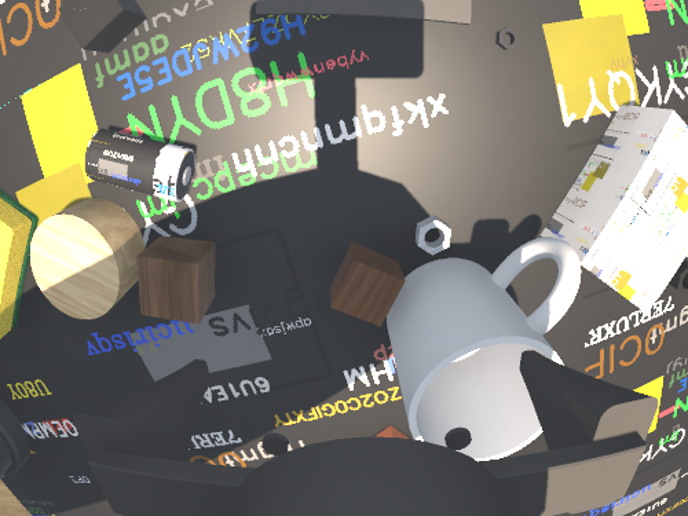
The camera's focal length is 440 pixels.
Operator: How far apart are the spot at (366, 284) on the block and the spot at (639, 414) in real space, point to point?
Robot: About 0.137 m.
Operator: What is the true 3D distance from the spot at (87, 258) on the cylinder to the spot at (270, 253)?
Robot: 0.094 m
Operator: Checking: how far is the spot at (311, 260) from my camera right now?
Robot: Maybe 0.227 m.
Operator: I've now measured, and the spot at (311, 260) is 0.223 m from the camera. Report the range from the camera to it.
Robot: It's 0.223 m, as stated.
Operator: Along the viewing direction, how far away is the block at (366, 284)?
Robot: 0.2 m.
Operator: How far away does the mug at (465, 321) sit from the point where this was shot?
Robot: Depth: 0.164 m.
